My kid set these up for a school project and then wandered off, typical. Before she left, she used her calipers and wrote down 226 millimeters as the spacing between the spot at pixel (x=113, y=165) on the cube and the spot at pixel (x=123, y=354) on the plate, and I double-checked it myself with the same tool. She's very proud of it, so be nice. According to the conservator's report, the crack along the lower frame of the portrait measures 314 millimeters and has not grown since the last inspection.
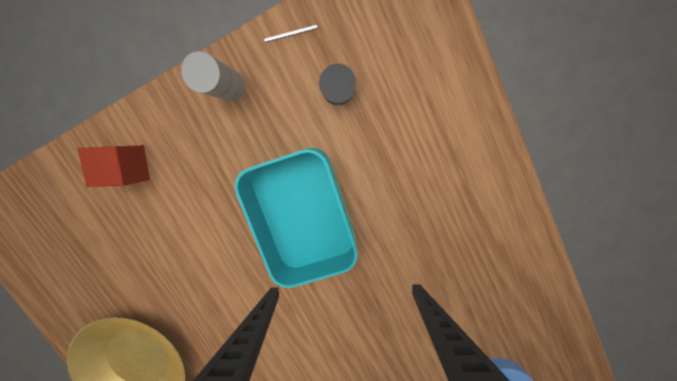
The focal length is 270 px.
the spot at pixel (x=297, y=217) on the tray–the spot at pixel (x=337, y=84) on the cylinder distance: 130 millimeters.
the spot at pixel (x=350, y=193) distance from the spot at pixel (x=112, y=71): 850 millimeters.
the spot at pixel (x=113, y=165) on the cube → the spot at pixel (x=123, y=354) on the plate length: 226 millimeters.
